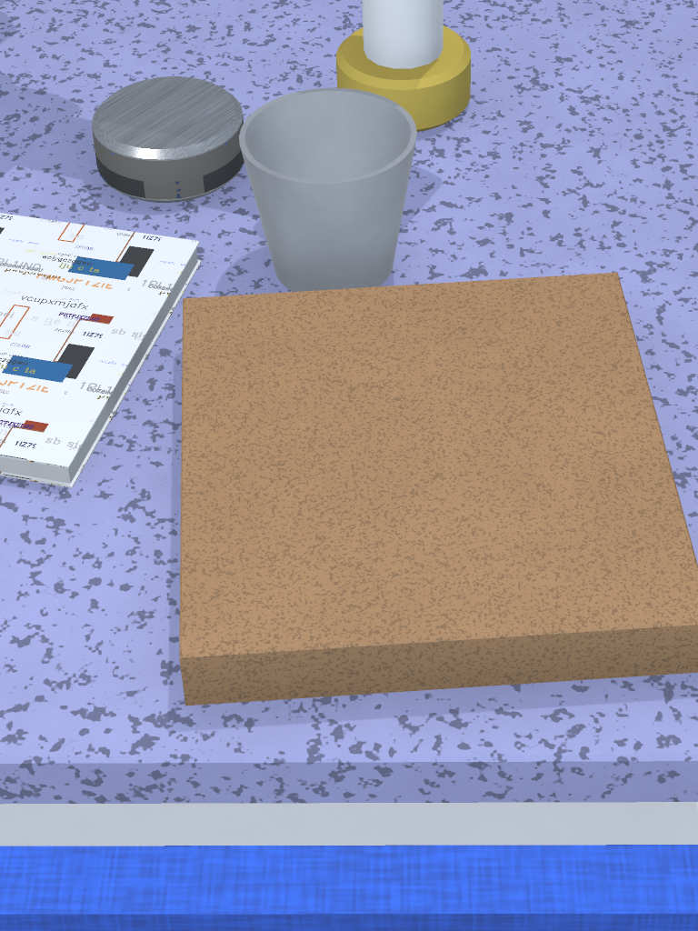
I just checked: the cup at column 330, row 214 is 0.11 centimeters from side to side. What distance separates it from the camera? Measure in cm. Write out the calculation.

0.11 centimeters can't be right, so I'll go by the picture.
Physical size ≈ 7.7 cm
Edges: (254, 193), (407, 184)
Size in the image = √((407 - 254)² + (193 - 184)²) = 153 px
Focal length ≈ 1940 px
Distance from the camera = focal length × physical size / size in the image = 1940 × 7.7 / 153 = 97.6 cm
